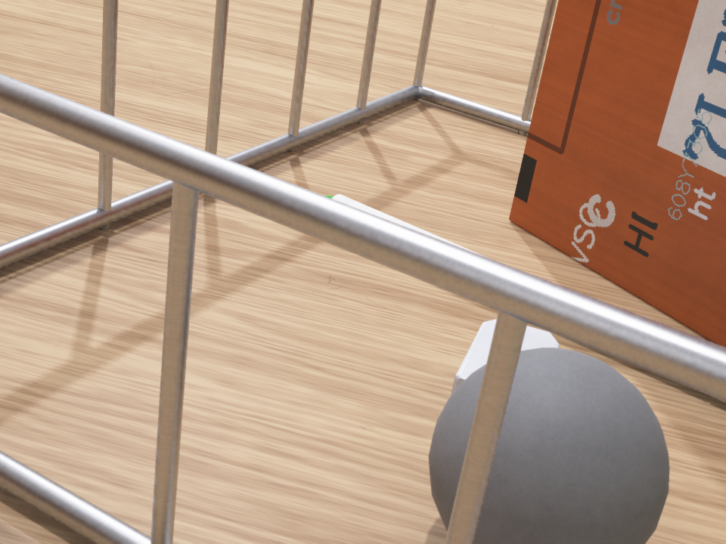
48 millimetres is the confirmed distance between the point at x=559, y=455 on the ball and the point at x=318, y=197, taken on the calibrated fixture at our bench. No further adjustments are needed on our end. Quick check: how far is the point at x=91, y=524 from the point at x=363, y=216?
65 millimetres

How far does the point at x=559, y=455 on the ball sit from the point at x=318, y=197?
48 millimetres

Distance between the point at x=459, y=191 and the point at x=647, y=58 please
69 millimetres

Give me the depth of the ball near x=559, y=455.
126 millimetres

